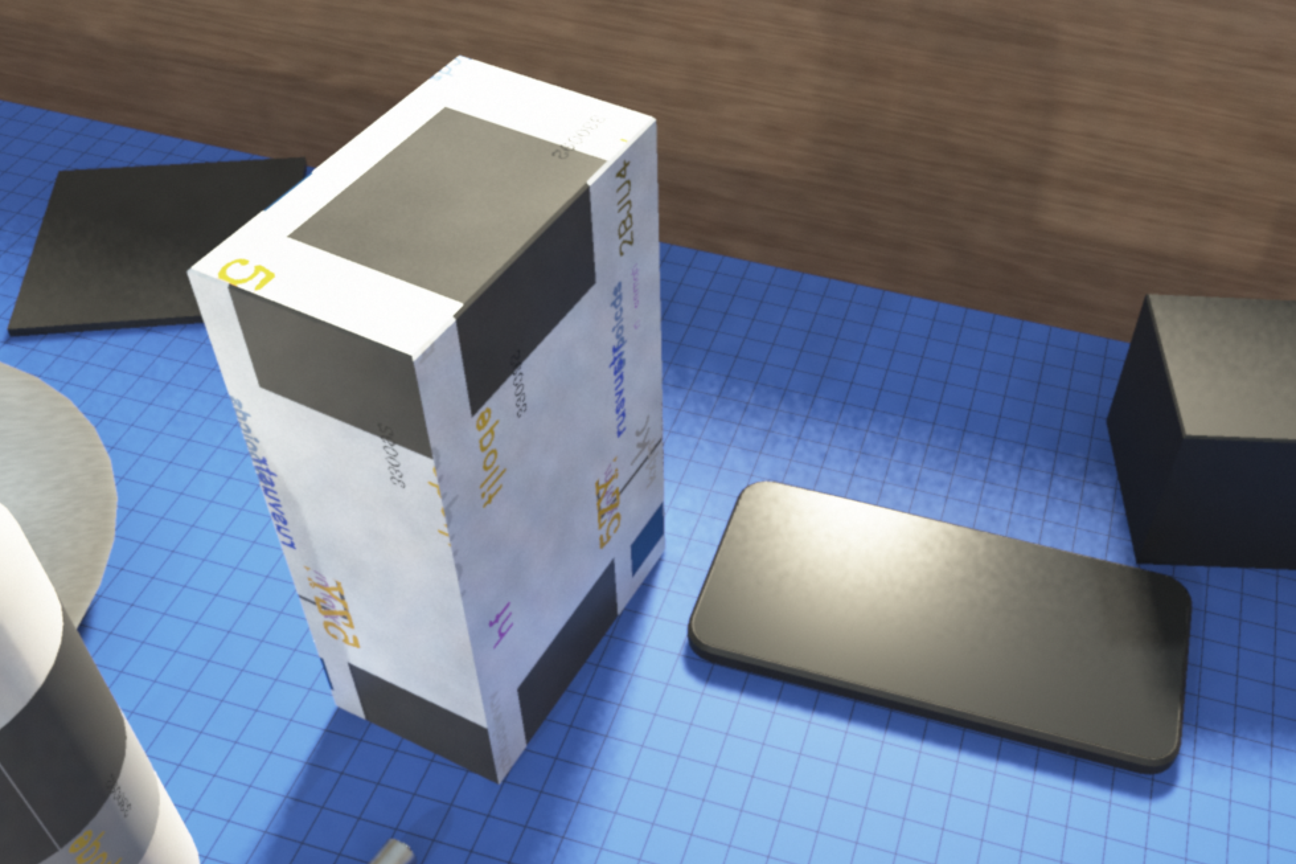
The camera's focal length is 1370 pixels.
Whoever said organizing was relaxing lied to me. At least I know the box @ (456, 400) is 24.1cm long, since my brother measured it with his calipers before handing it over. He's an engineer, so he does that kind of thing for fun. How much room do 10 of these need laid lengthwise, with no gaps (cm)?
That would be 241cm.

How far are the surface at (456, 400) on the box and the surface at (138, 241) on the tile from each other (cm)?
42cm

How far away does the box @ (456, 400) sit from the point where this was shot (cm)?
It's 38.1cm away.

